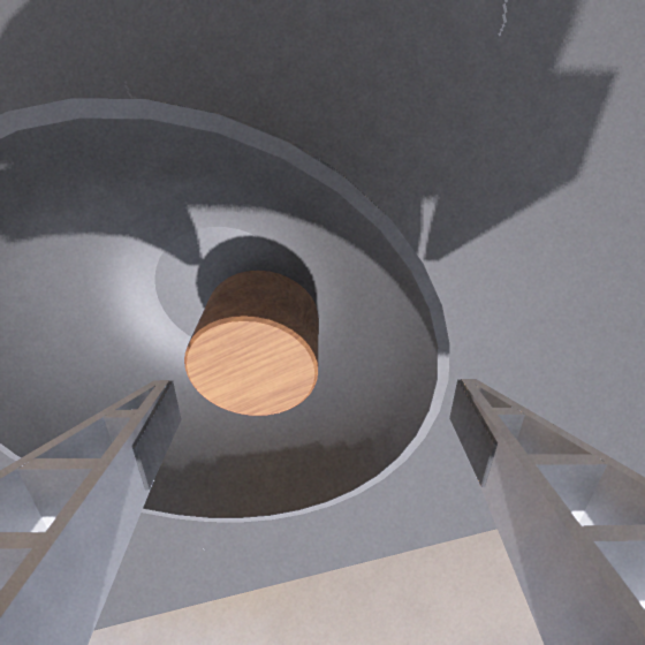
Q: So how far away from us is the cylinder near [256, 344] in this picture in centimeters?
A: 12
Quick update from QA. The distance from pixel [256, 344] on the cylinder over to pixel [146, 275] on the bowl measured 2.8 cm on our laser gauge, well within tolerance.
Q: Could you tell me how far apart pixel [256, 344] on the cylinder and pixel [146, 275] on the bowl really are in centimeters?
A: 2.8
